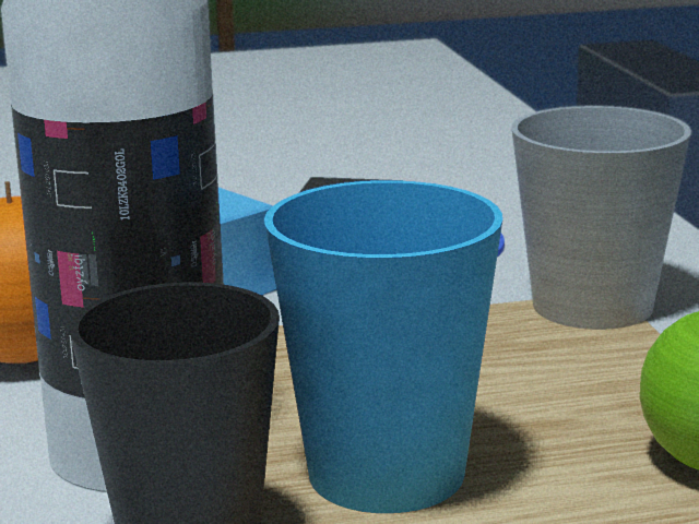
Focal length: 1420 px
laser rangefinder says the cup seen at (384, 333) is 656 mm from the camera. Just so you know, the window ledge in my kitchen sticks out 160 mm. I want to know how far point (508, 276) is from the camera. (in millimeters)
Approx. 1005 mm
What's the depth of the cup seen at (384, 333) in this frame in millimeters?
656 mm
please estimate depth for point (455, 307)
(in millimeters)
Approx. 662 mm
